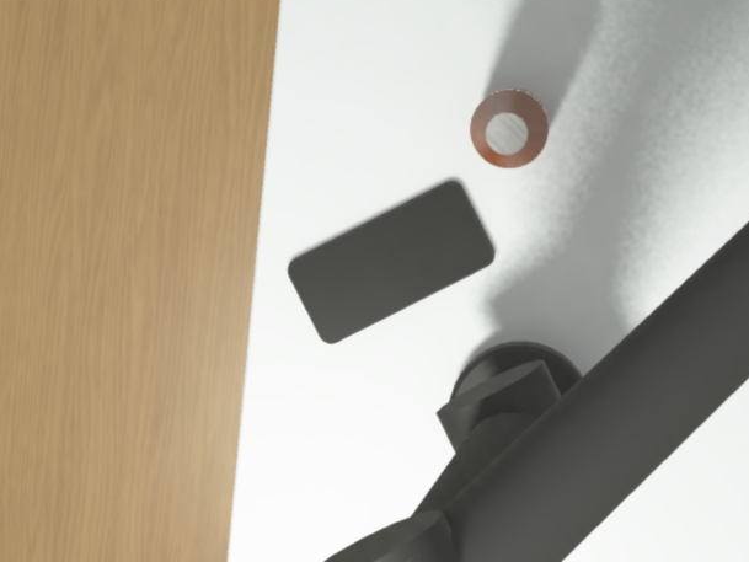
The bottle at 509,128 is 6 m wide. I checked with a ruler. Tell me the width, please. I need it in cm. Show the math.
6 m can't be right, so I'll go by the picture.
Distance from the camera ≈ 165.8 cm
Edges: (470, 127), (547, 127)
Apparent span = 547 - 470 = 77 px
Focal length ≈ 2200 px
Actual span = distance from the camera · apparent span / focal length = 165.8 · 77 / 2200 = 5.8 cm
